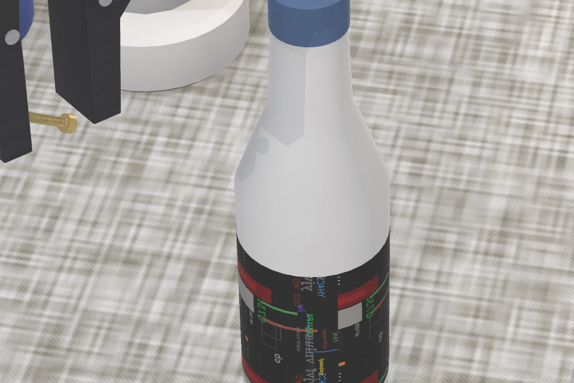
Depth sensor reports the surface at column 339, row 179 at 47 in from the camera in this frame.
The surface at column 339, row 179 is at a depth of 47 in.
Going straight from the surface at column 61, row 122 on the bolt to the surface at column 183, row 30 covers 23.7 in.
